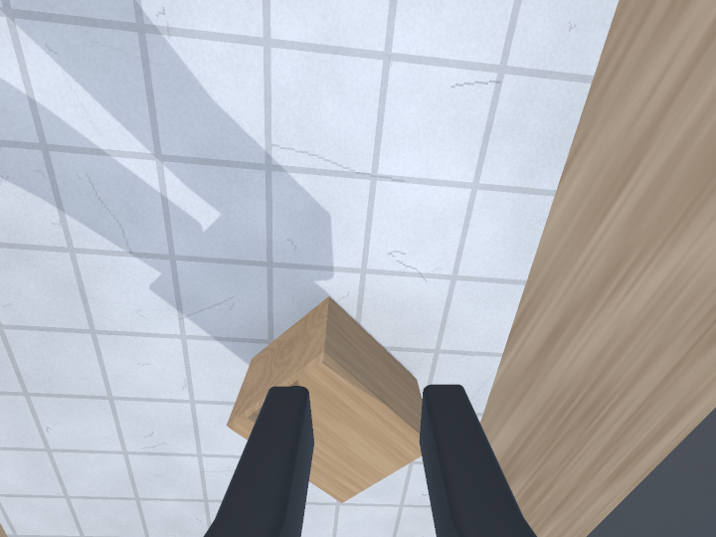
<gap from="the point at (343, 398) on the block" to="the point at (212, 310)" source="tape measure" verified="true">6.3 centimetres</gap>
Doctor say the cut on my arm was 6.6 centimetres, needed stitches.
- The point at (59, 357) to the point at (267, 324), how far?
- About 8.6 centimetres.
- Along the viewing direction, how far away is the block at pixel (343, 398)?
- About 10.5 centimetres.
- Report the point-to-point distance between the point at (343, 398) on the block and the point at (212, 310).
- 6.3 centimetres.
